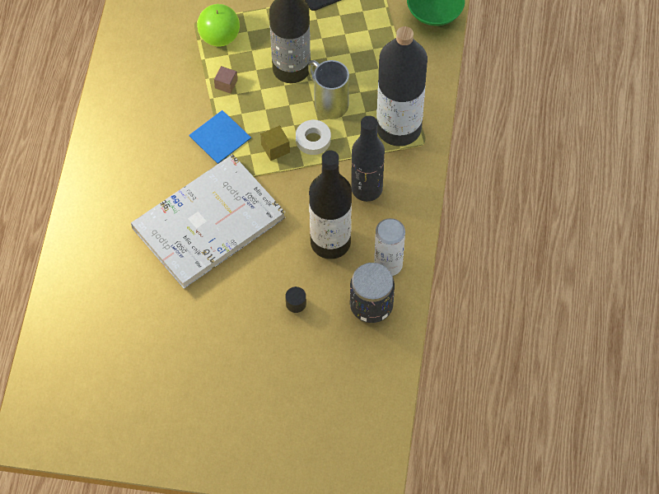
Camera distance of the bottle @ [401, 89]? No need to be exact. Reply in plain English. The distance between the lens and the bottle @ [401, 89] is 3.1 m.
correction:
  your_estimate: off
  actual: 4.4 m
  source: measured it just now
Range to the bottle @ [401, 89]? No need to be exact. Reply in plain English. The distance from the camera to the bottle @ [401, 89] is 4.4 m.
